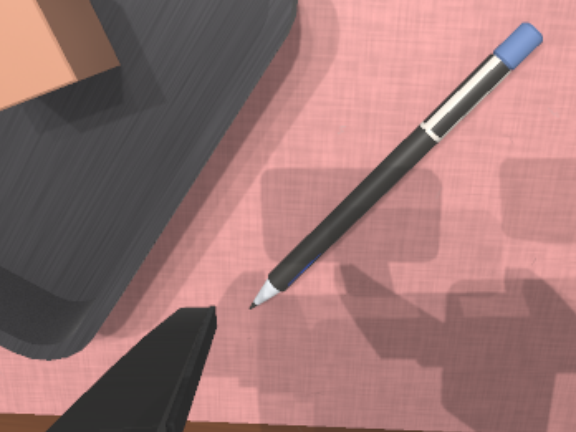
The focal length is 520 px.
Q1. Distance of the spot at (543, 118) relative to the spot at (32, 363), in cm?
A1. 21.4

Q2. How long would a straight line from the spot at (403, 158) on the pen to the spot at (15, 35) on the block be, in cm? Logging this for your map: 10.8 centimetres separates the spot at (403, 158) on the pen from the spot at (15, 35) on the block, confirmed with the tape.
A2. 10.8

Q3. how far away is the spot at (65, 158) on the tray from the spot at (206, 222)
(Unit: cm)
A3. 4.9

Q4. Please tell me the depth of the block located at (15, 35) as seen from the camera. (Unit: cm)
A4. 12.4

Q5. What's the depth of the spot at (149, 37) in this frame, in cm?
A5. 15

